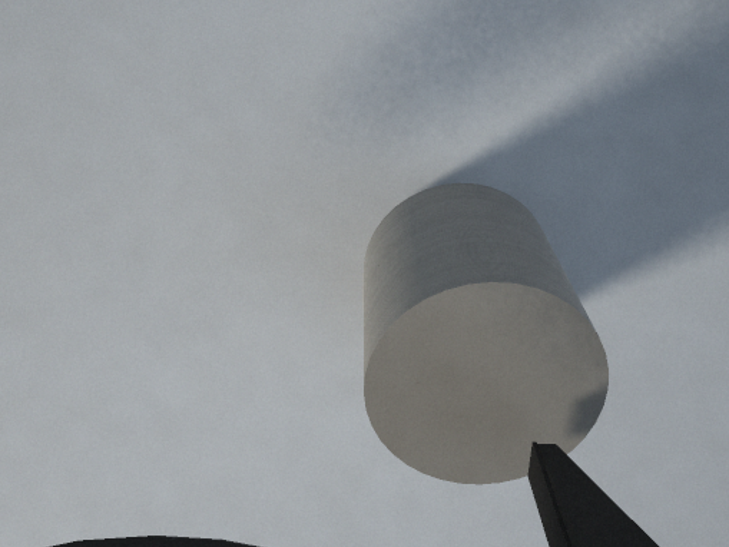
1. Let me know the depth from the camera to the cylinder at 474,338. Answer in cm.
~13.9 cm.
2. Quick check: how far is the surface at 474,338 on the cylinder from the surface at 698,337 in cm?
~8.7 cm.
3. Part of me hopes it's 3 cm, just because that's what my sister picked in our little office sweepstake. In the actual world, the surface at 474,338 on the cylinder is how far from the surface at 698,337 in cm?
~8.7 cm.
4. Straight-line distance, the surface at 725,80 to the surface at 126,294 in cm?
~14.5 cm.
